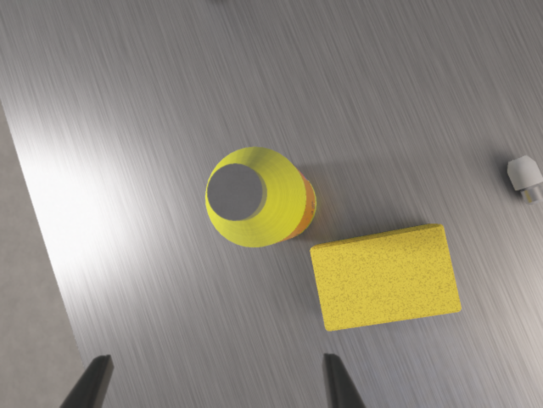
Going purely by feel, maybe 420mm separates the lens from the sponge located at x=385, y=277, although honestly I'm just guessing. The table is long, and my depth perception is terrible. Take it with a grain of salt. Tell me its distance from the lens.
Close to 311mm.

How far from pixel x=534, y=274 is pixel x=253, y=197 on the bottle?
About 248mm.

